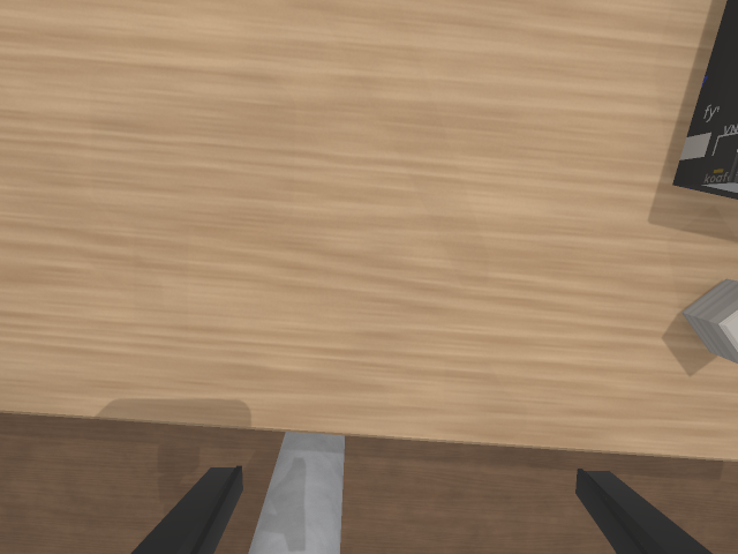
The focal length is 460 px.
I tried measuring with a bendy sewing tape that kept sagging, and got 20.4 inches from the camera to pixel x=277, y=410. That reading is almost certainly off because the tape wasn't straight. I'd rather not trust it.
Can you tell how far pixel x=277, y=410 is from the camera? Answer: 6.6 inches
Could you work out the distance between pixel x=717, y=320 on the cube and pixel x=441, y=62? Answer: 4.9 inches
